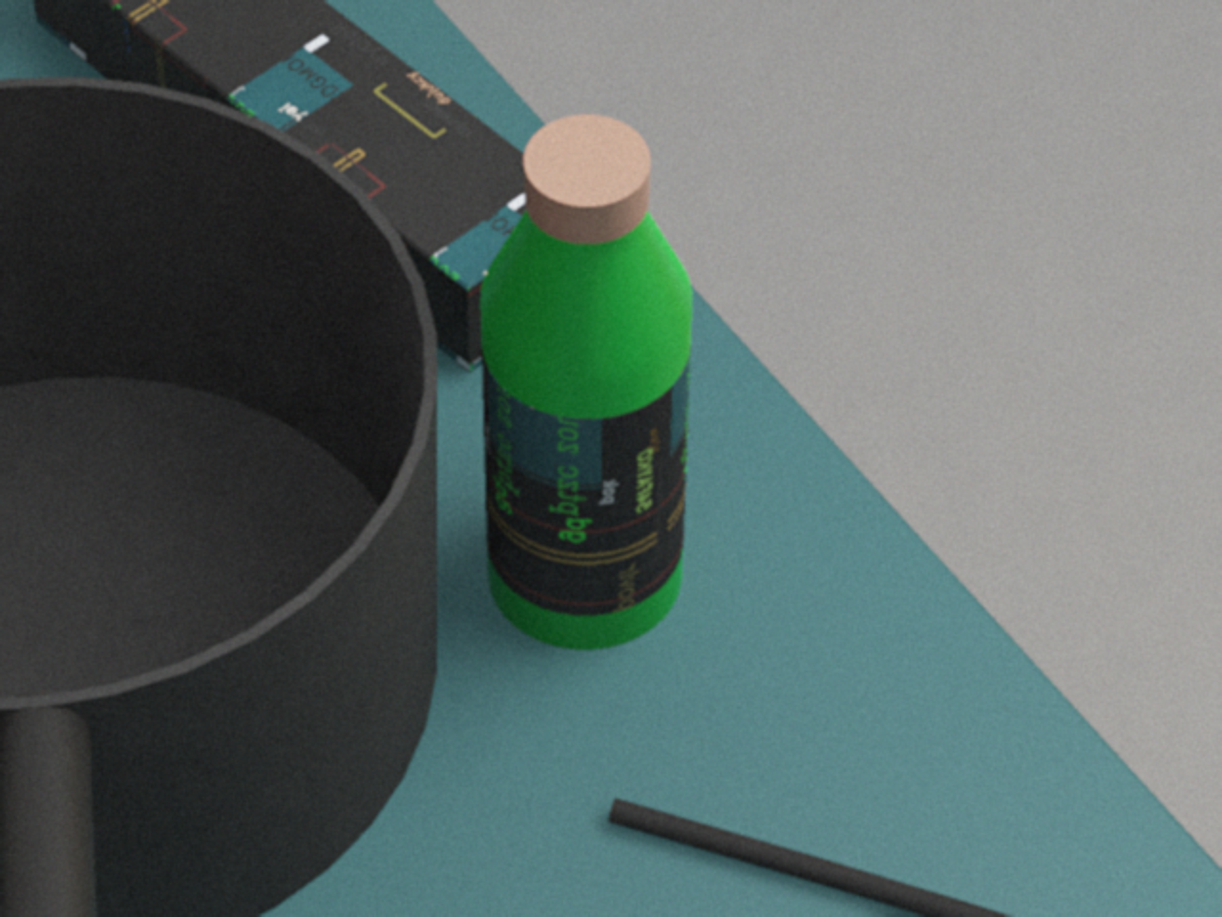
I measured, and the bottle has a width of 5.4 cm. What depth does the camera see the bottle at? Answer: Seen from the camera, the bottle lies at a depth of 102.5 cm.
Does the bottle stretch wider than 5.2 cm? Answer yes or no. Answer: yes
